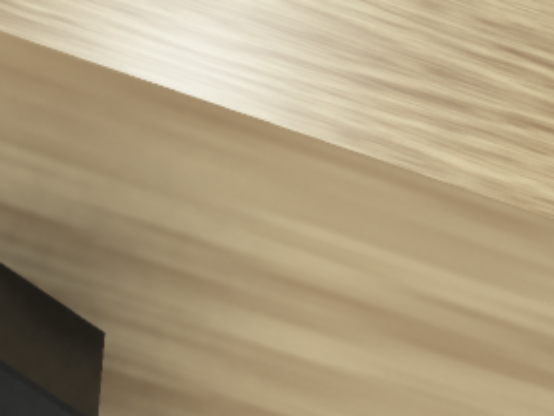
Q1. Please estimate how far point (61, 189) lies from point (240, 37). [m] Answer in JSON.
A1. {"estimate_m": 0.046}

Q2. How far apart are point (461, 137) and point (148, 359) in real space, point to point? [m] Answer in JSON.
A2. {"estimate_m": 0.078}

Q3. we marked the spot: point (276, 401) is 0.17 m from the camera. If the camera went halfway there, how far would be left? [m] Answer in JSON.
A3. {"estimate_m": 0.085}

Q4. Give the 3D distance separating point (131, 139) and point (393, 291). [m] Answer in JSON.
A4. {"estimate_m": 0.059}

